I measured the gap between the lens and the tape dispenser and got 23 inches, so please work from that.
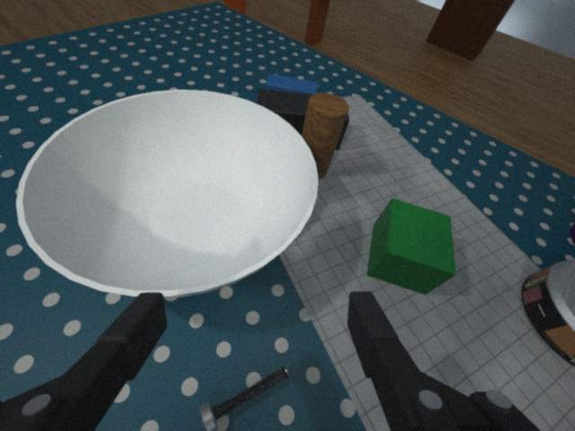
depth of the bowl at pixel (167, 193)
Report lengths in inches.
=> 9.9
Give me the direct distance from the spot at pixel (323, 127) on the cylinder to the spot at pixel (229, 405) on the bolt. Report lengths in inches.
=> 8.6
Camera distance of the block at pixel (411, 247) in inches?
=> 8
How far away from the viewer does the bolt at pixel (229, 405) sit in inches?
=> 6.3
